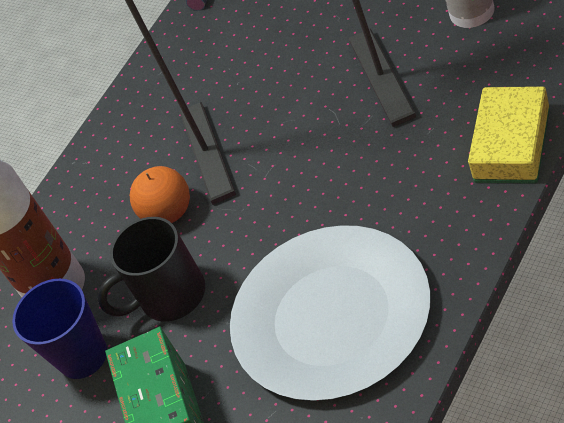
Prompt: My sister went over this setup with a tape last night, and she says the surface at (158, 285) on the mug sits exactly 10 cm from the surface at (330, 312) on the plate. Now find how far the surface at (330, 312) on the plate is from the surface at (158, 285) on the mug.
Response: 10 cm

